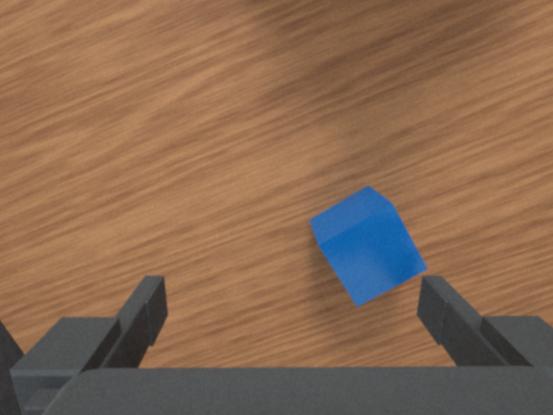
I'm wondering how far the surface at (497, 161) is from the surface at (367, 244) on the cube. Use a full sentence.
Measured in 3D, the distance from the surface at (367, 244) on the cube to the surface at (497, 161) is 91 mm.

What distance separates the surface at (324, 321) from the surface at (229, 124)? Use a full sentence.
The vector from the surface at (324, 321) to the surface at (229, 124) has a length of 128 mm.

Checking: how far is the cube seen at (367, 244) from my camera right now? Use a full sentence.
The z-distance from the camera to the cube seen at (367, 244) is 150 mm.

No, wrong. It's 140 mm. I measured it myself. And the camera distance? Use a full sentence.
Along the camera's viewing axis, the cube seen at (367, 244) is 140 mm out.

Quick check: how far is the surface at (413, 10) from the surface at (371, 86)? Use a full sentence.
As the crow flies, the surface at (413, 10) to the surface at (371, 86) is 35 mm.

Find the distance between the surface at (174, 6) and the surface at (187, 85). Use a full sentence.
From the surface at (174, 6) to the surface at (187, 85) it is 32 mm.

